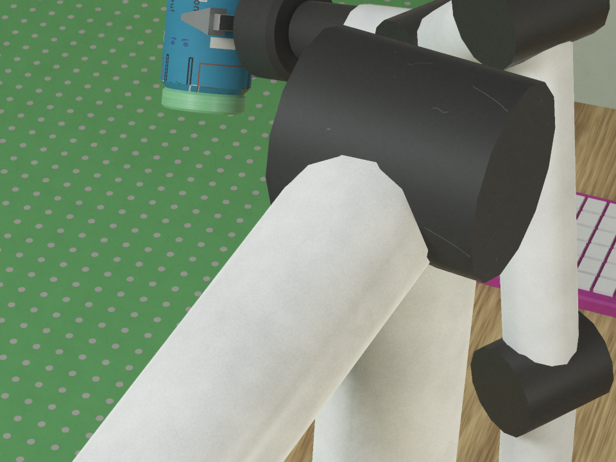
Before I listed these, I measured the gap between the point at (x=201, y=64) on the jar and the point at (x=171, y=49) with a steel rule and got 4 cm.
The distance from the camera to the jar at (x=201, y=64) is 233 cm.
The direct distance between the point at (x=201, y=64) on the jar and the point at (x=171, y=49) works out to 4 cm.
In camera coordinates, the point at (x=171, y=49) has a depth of 235 cm.
